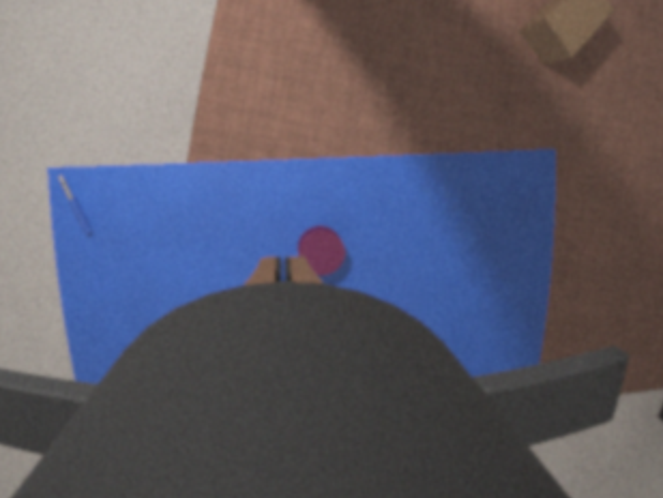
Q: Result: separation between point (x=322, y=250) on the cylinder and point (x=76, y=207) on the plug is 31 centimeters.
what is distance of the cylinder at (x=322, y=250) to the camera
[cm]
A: 52.9 centimeters
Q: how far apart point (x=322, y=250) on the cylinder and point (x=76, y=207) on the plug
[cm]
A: 31 centimeters
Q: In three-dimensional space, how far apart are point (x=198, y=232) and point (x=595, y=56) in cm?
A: 60.4 centimeters
